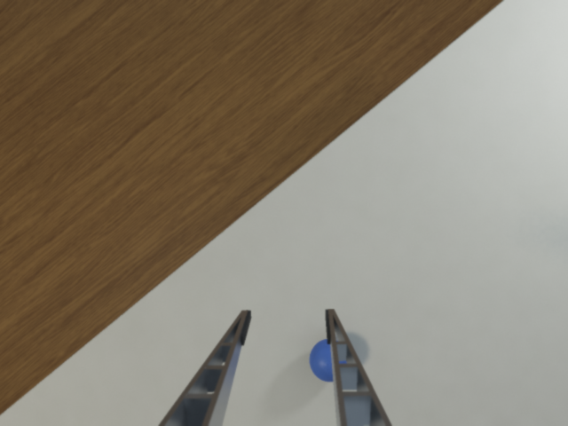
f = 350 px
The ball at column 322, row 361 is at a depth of 353 millimeters.
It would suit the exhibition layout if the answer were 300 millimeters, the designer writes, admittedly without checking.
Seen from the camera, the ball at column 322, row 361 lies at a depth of 353 millimeters.
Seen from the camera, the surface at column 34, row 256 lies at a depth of 1226 millimeters.
